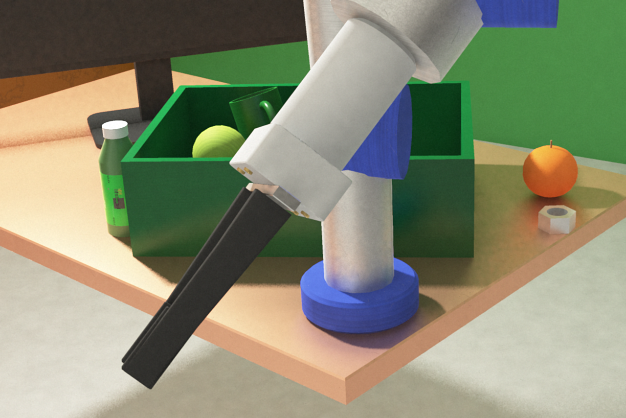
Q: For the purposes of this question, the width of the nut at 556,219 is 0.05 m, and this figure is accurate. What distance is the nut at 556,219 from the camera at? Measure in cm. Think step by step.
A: Physical size = 5.0 cm (as stated)
Opposite edges: (538, 219), (575, 219)
Size in the image = 575 - 538 = 37 px
Focal length ≈ 1080 px
Distance from the camera = focal length · physical size / size in the image = 1080 · 5.0 / 37 = 145.9 cm
